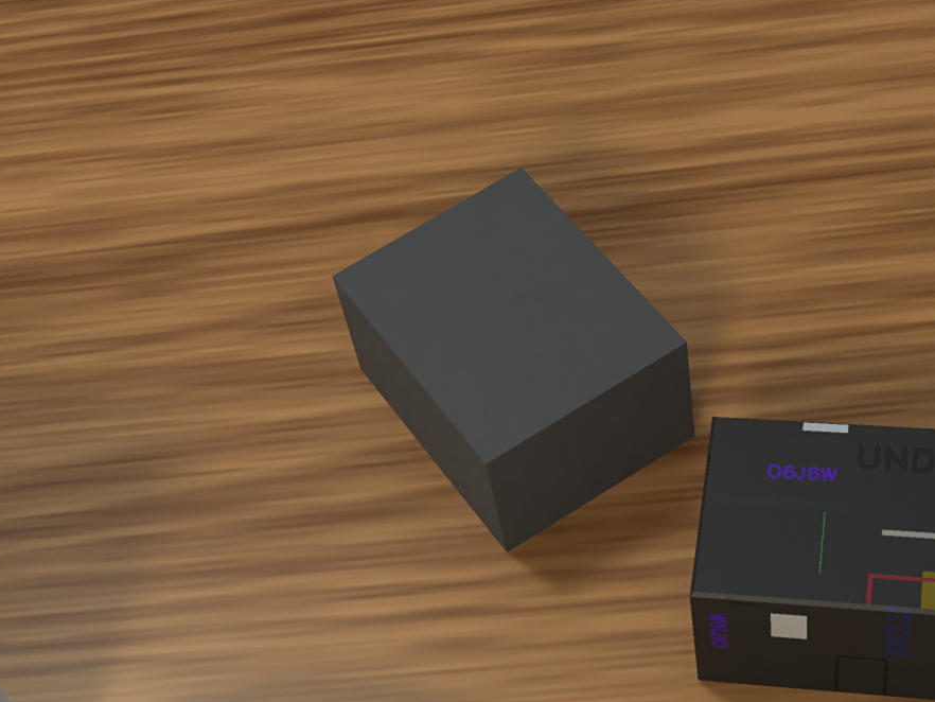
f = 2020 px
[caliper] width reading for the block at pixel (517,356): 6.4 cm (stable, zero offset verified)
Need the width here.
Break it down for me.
Real span ≈ 6.4 cm, as given
So the width is 6.4 cm.
